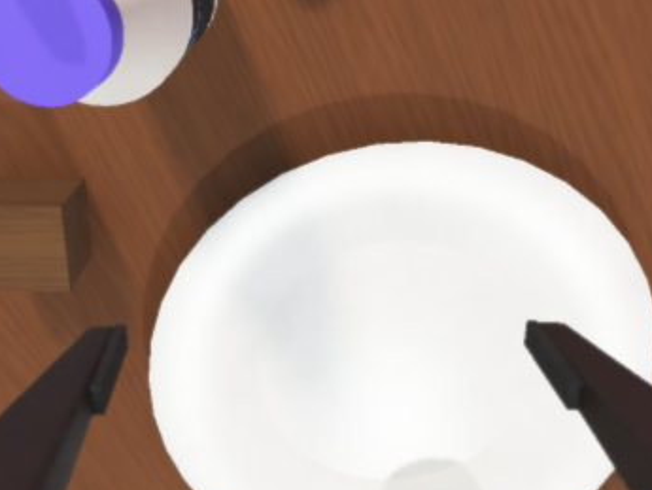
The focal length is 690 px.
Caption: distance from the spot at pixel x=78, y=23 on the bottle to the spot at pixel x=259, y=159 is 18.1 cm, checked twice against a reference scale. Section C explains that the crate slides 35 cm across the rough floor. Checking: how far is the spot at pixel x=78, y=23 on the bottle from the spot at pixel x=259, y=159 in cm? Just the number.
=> 18.1
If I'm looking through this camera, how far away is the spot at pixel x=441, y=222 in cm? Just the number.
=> 33.2
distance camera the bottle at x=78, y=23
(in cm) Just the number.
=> 14.3
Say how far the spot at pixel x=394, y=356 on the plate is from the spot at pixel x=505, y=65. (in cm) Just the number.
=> 15.3
